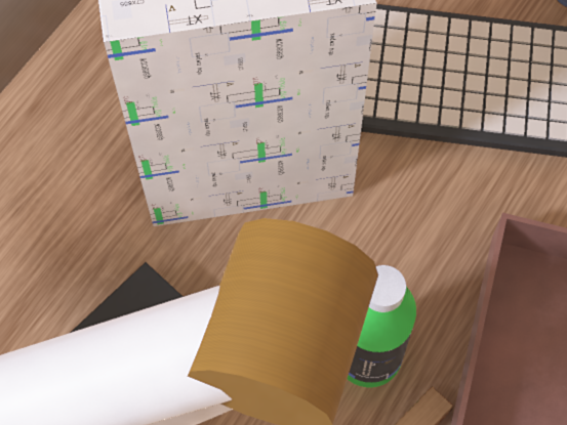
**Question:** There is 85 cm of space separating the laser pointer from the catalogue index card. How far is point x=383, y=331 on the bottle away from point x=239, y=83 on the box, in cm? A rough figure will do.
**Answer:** 20

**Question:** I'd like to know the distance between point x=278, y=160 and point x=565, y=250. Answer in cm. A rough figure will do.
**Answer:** 25

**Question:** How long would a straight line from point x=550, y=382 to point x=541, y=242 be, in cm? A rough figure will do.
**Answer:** 12

